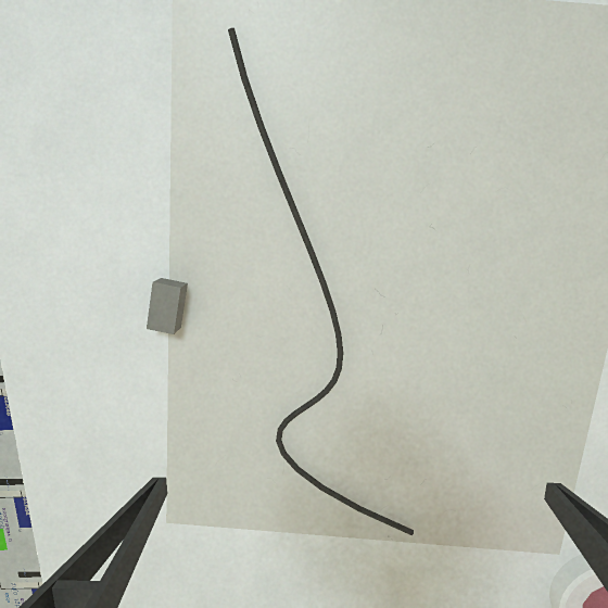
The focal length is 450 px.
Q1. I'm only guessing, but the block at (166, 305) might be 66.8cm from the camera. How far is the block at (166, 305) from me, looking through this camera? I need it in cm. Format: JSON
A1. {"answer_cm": 35.2}

